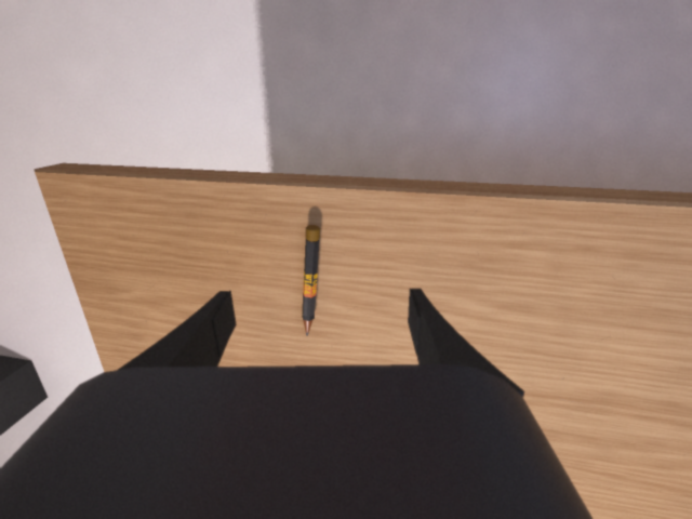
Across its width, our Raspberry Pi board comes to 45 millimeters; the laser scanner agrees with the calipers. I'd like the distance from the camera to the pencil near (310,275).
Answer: The z-distance from the camera to the pencil near (310,275) is 267 millimeters.
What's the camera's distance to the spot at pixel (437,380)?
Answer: The distance between the lens and the spot at pixel (437,380) is 64 millimeters.
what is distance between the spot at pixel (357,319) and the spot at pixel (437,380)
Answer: A straight line from the spot at pixel (357,319) to the spot at pixel (437,380) would be 223 millimeters long.
